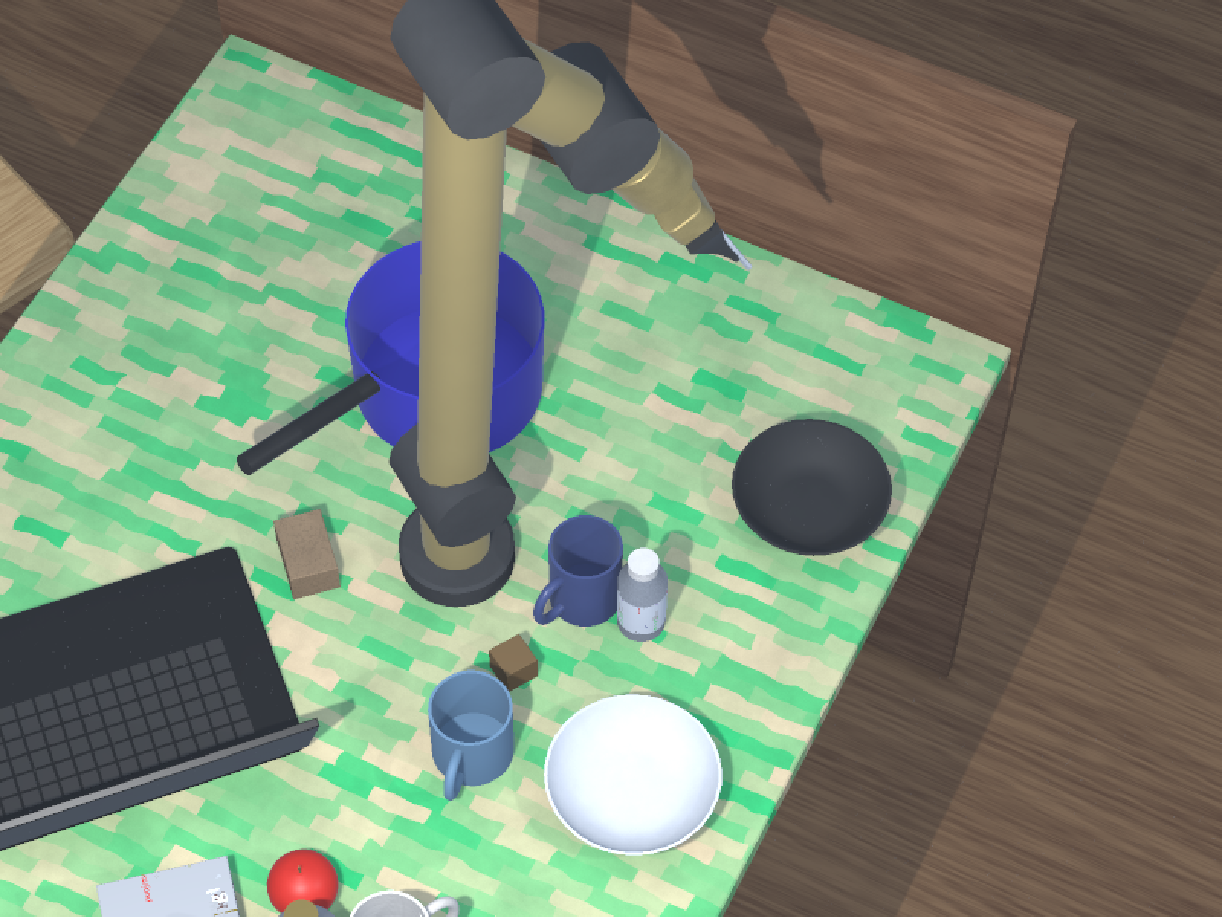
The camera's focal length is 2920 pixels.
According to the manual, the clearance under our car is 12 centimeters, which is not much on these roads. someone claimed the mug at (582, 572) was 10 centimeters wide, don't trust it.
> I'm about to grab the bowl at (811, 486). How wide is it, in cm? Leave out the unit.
16
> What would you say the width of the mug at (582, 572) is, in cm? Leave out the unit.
7
